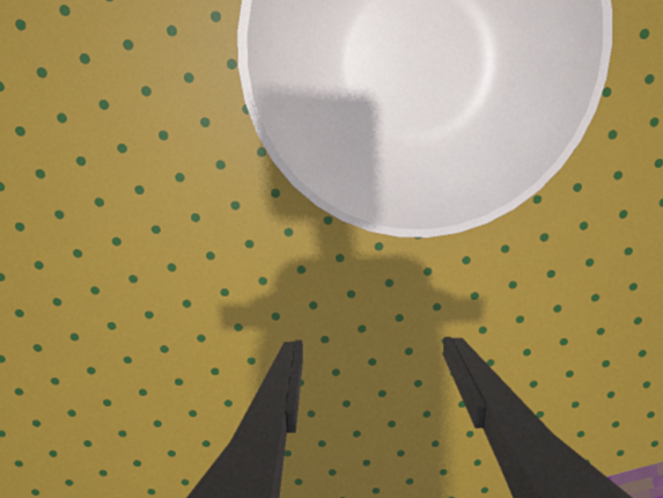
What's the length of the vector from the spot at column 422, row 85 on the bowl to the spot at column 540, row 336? About 128 mm, straight-line.
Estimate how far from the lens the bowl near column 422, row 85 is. Somewhere near 194 mm.
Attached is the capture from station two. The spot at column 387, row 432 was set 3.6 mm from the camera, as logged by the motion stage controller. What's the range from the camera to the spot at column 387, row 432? About 244 mm, going by the photo. Is 3.6 mm a typo?
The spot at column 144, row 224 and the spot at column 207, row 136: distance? Around 47 mm.
